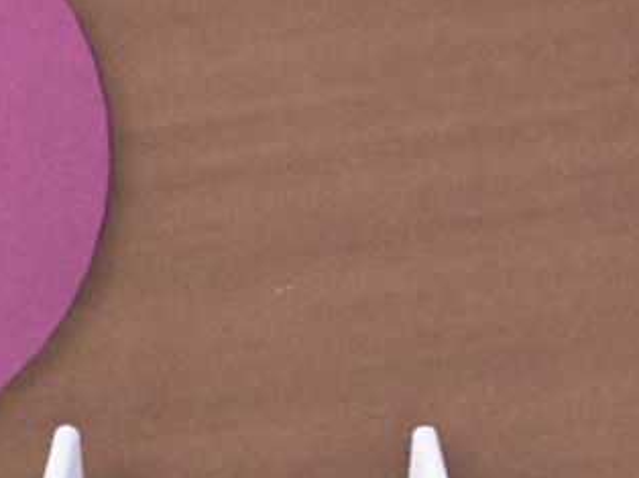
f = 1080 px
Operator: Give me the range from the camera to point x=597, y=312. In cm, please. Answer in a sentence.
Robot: The z-distance from the camera to point x=597, y=312 is 16.3 centimeters.
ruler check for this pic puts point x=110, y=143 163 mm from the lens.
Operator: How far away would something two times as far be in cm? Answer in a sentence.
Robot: That comes to 32.6 centimeters.
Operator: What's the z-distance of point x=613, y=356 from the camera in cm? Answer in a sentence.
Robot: Point x=613, y=356 sits 16.3 centimeters from the camera.
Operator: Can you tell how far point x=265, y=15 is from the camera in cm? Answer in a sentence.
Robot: Along the camera's viewing axis, point x=265, y=15 is 16.4 centimeters out.
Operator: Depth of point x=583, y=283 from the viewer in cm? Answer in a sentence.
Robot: The scene depth at point x=583, y=283 is 16.3 centimeters.
